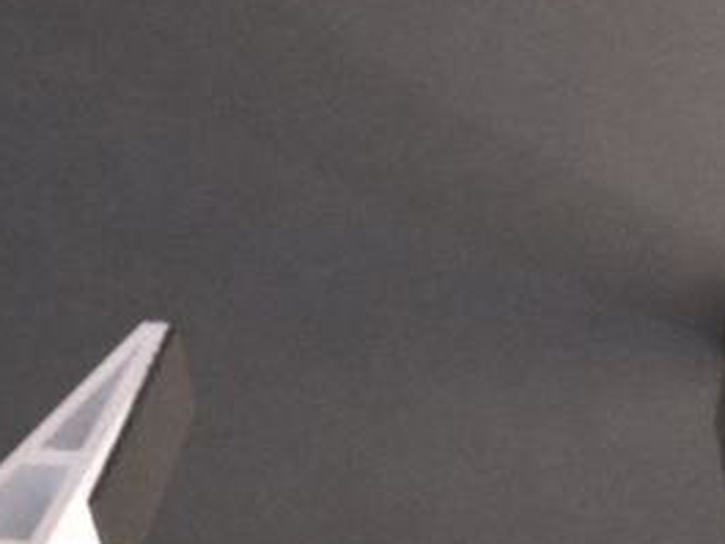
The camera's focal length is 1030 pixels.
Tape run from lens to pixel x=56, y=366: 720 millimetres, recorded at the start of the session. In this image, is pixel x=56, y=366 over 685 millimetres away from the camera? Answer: Yes.
